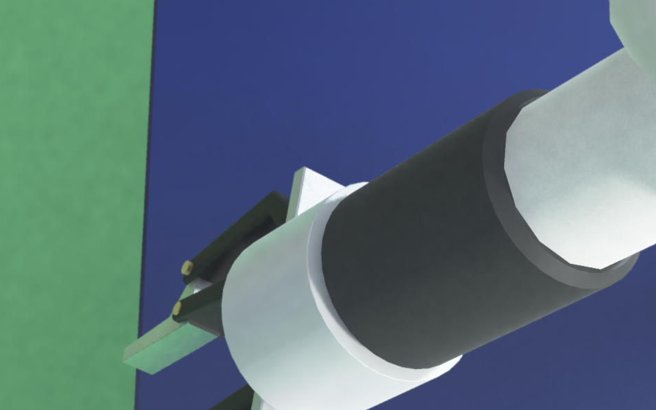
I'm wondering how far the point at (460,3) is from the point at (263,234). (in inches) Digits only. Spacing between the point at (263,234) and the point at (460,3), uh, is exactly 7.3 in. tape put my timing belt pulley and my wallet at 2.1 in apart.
7.3
